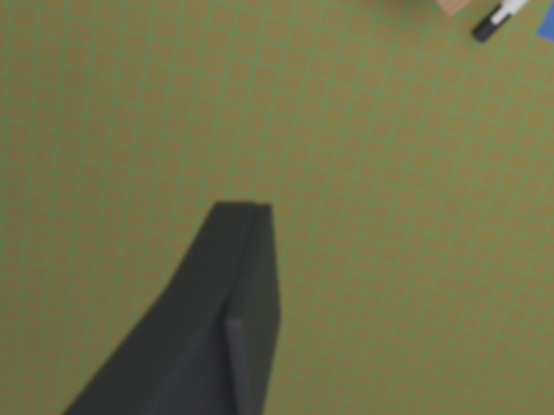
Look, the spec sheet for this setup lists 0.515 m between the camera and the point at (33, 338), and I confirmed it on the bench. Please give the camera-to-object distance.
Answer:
0.515 m
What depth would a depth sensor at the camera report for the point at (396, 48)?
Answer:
0.368 m
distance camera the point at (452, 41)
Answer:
0.362 m
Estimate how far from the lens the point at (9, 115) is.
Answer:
0.418 m
